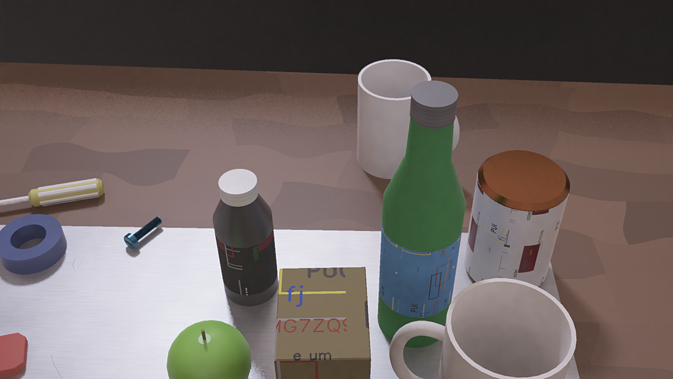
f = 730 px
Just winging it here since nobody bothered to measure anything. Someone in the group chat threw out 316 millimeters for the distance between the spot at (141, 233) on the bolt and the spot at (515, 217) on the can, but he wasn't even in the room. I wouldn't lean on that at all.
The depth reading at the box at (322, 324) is 462 millimeters.
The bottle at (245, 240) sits 578 millimeters from the camera.
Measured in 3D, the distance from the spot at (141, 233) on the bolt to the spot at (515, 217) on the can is 345 millimeters.
